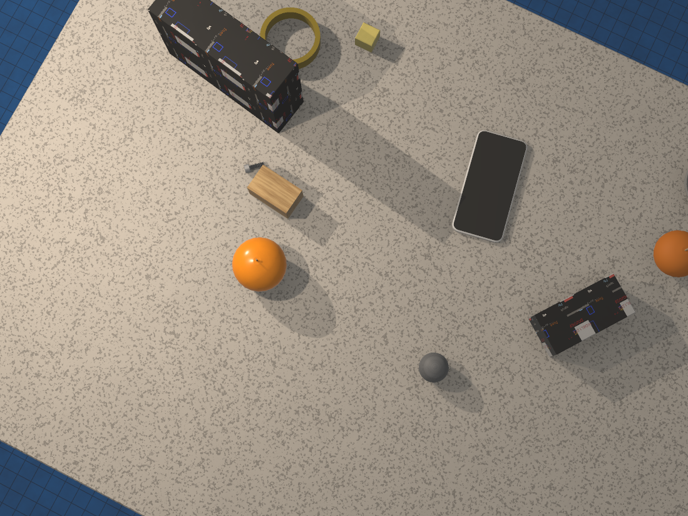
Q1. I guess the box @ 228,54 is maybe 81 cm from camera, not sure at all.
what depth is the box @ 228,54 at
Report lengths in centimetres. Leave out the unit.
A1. 129

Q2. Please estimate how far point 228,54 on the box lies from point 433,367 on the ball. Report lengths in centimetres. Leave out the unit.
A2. 52

